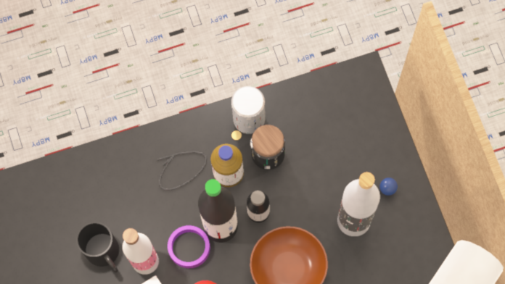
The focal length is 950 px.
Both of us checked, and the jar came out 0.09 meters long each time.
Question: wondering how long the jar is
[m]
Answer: According to the information above, 0.09 meters.

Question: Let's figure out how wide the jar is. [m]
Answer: 0.06 meters

